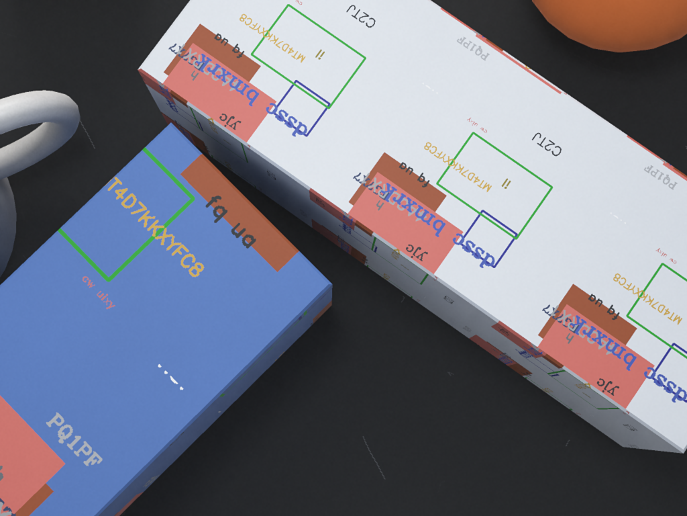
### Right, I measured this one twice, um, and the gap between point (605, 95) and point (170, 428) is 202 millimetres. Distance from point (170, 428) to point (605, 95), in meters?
I get 0.202 m.

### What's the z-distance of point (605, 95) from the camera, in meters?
0.441 m.

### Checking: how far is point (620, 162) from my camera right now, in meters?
0.362 m.

